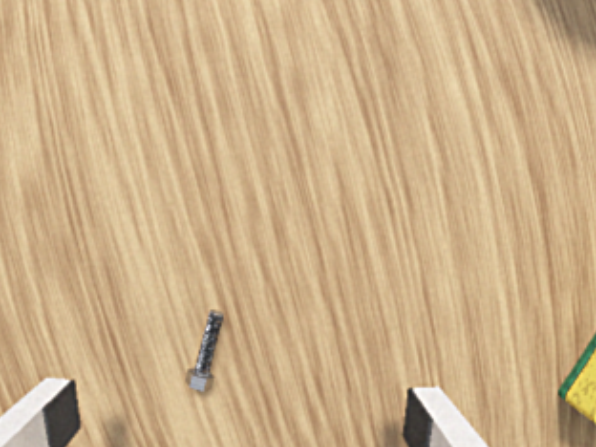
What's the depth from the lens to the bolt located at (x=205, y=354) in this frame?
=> Relative to the camera, the bolt located at (x=205, y=354) sits at a depth of 173 millimetres.
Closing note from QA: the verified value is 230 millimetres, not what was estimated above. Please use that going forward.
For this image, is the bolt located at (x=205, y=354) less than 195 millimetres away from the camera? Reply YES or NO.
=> NO.
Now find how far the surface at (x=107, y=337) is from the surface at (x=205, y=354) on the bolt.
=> Measured in 3D, the distance from the surface at (x=205, y=354) on the bolt to the surface at (x=107, y=337) is 55 millimetres.
